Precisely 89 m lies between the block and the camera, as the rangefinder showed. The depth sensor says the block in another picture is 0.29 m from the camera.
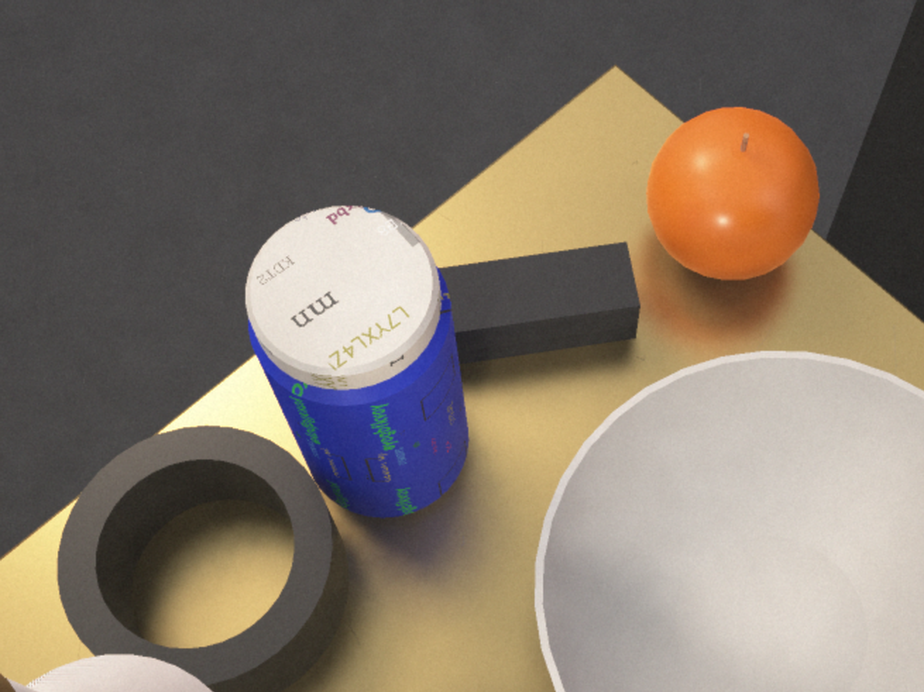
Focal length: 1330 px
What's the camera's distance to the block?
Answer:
It looks closer to 0.575 m, so I'd double-check that 89 m.
